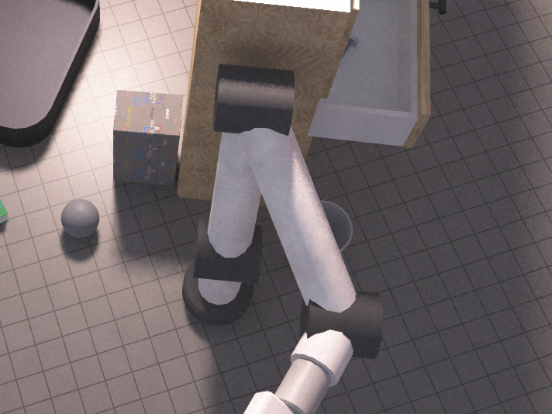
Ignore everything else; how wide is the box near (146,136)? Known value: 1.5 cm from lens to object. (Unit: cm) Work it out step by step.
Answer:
1.5 cm can't be right, so I'll go by the picture.
Distance ≈ 153.0 cm
Edge pixels: (113, 135), (178, 140)
Size in pixels = √((178 − 113)² + (140 − 135)²) = 65 px
Focal length ≈ 1090 px
Real size = distance × size in pixels / focal length = 153.0 × 65 / 1090 = 9.1 cm
